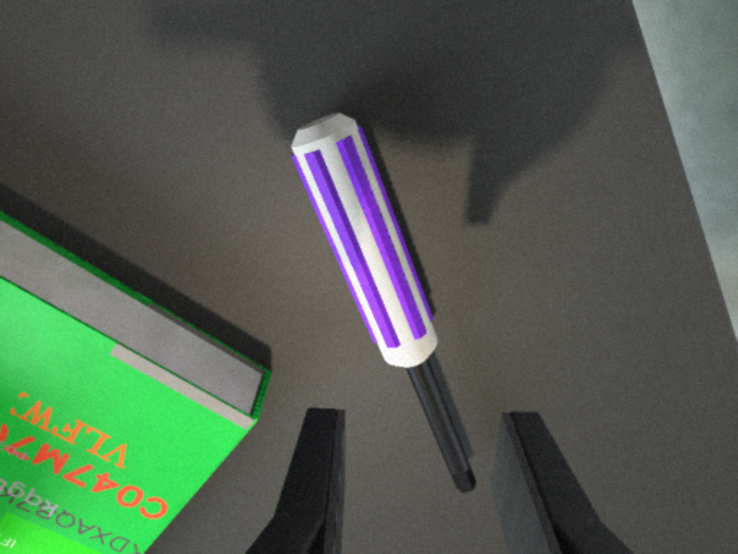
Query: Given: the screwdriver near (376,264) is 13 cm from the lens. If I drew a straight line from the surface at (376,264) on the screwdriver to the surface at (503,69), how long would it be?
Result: I get 6 cm.
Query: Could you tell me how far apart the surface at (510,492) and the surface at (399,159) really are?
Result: Straight line: 9 cm.
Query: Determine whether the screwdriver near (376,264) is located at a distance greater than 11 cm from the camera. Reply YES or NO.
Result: YES
